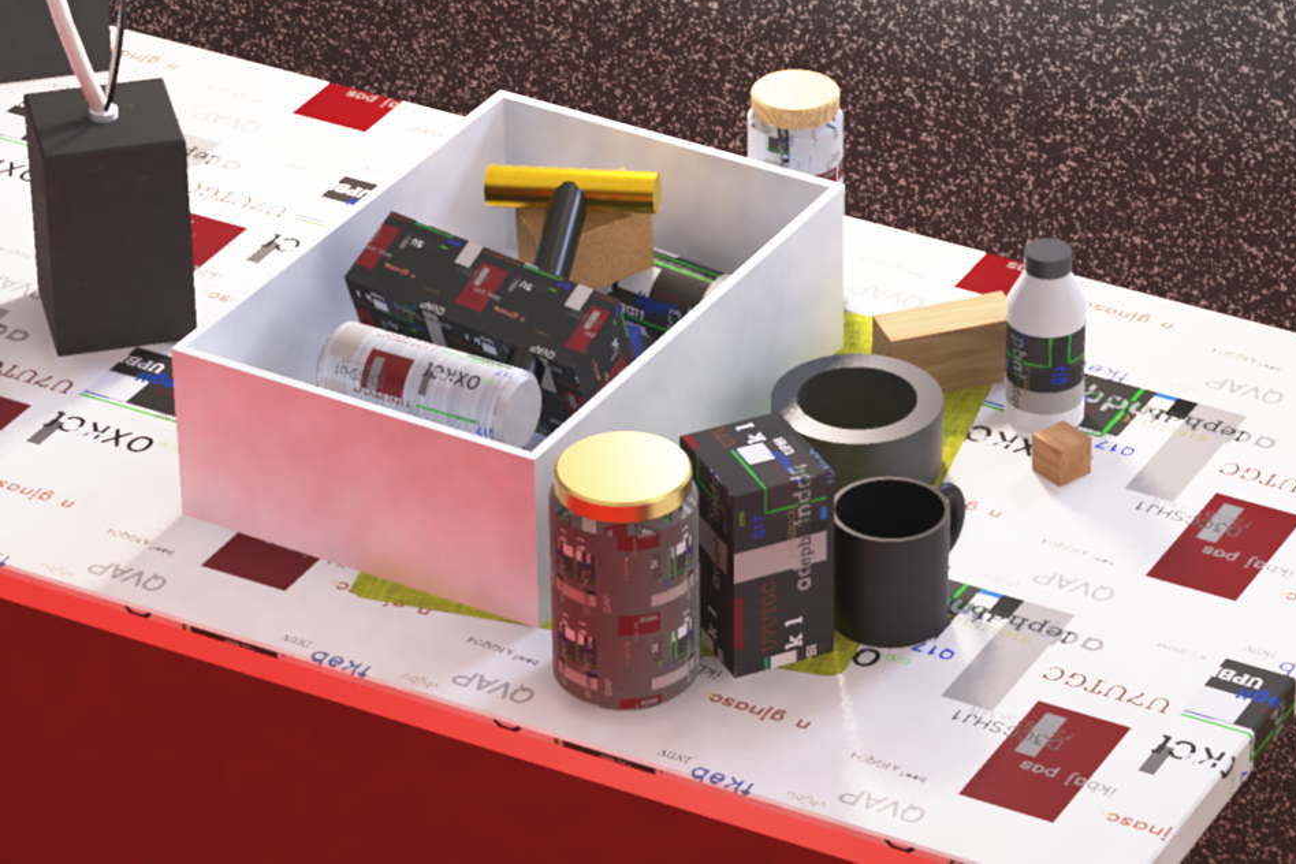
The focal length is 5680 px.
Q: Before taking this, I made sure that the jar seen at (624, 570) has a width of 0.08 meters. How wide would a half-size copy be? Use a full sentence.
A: It works out to 0.04 meters.
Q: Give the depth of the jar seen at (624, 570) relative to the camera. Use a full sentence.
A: The distance from the camera to the jar seen at (624, 570) is 3.09 meters.
